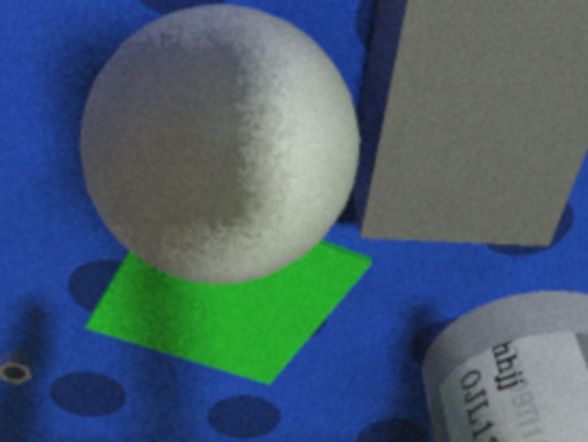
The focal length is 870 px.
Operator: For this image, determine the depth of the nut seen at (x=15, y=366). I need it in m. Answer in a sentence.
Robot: That's 0.263 m.
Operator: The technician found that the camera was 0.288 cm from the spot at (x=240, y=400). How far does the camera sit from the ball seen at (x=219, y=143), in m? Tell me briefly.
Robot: 0.15 m, roughly.
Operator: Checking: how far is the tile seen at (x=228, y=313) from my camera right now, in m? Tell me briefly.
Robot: 0.254 m.
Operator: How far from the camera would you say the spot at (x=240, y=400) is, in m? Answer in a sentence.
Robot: 0.288 cm can't be right. It looks like about 0.288 m.
